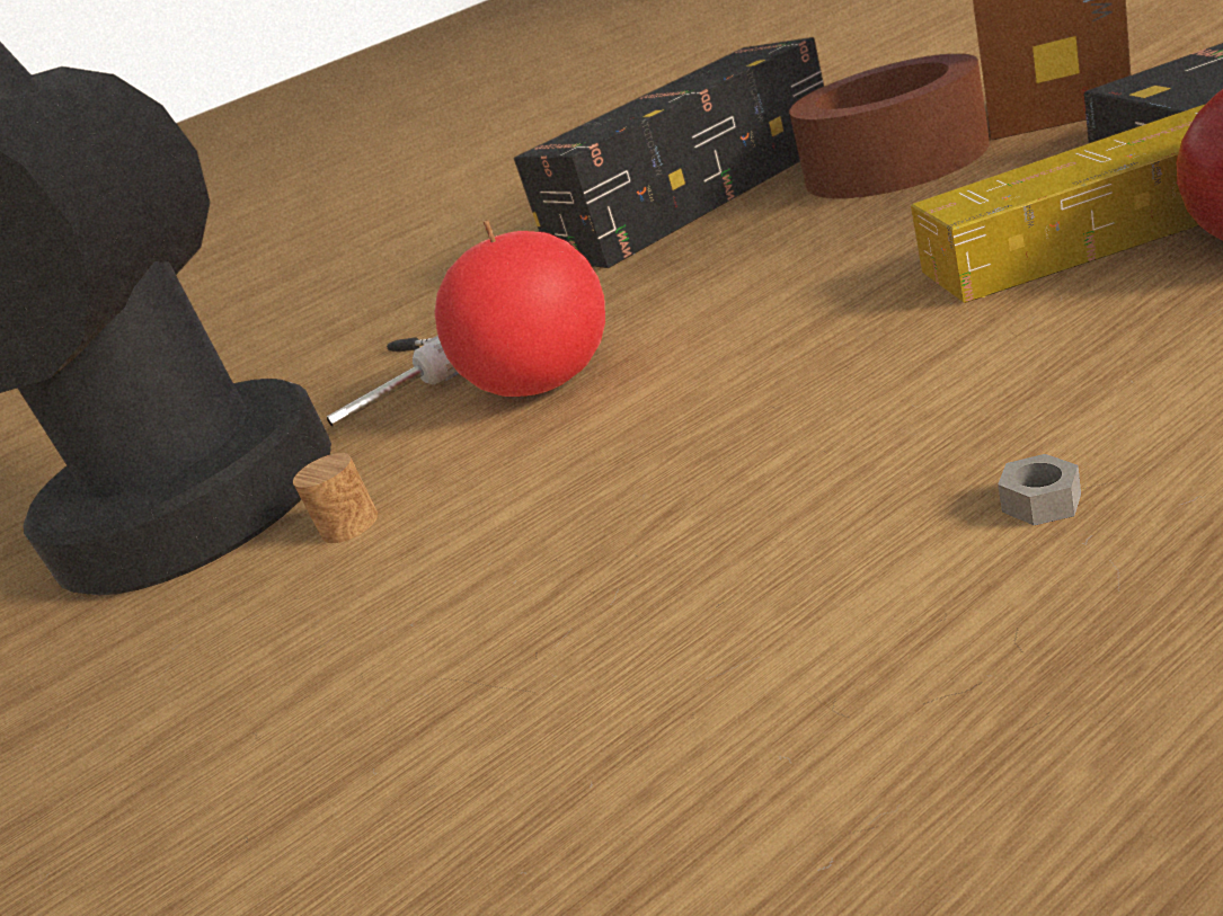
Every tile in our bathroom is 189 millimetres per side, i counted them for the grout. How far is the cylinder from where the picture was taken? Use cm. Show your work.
True span ≈ 3.6 cm
Endpoints: (316, 460), (354, 536)
Span in the image = √((354 − 316)² + (536 − 460)²) = 85 px
Focal length ≈ 990 px
Distance from the camera = focal length × true span ÷ span in the image = 990 × 3.6 ÷ 85 = 41.9 cm
